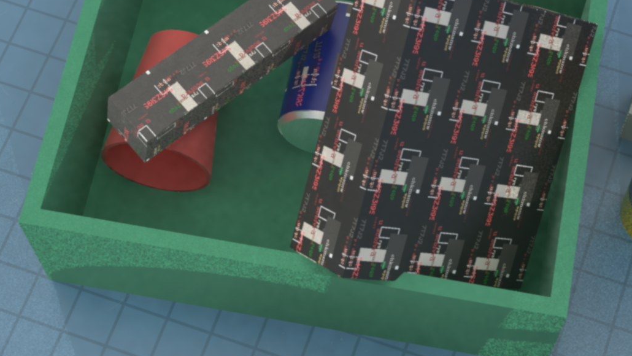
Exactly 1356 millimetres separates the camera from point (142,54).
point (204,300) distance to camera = 1238 millimetres.
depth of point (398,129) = 1077 millimetres.
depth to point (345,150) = 1099 millimetres.
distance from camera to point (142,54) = 1356 millimetres.
